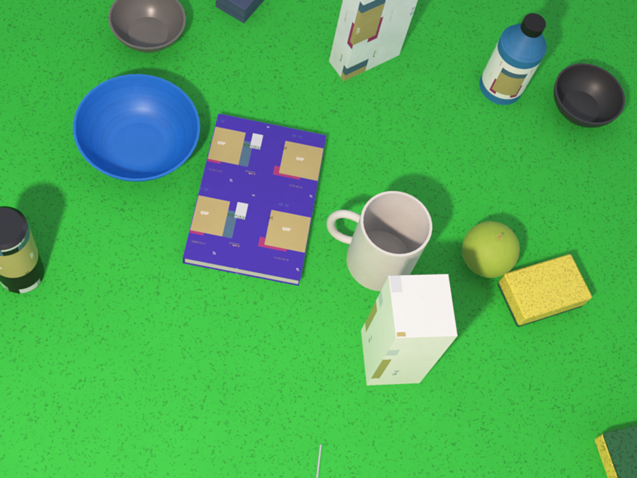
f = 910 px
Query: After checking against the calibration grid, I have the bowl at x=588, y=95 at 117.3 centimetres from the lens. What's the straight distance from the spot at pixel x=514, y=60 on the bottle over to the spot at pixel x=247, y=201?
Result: 35.7 centimetres
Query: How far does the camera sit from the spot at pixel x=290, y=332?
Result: 98.9 centimetres
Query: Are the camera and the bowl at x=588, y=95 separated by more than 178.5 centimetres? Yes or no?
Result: no
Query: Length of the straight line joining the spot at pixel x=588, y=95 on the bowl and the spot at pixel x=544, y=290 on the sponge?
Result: 30.3 centimetres
